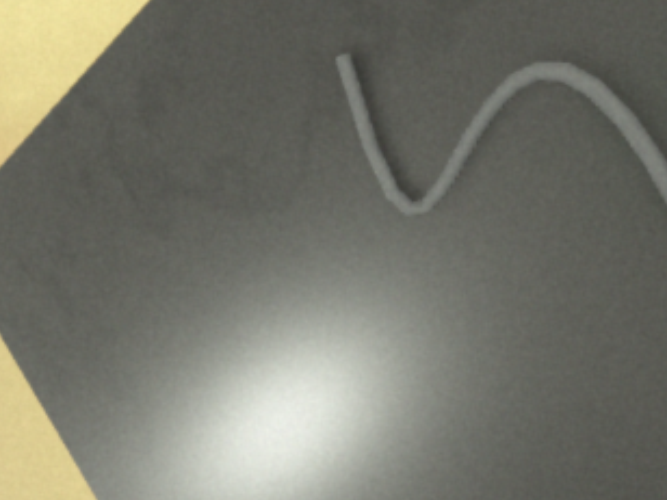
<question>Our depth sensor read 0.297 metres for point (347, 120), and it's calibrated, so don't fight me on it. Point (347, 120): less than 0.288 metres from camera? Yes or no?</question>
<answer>No</answer>
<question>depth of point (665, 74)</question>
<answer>~0.221 metres</answer>
